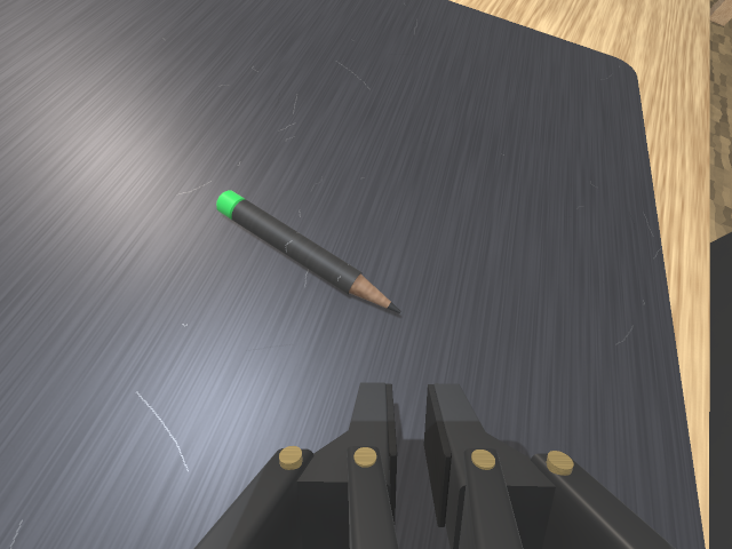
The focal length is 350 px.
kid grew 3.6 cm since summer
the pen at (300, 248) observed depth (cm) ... 13.5
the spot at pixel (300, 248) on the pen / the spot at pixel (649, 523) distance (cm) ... 15.7
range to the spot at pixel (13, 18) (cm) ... 18.2
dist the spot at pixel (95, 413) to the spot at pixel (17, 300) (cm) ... 5.2
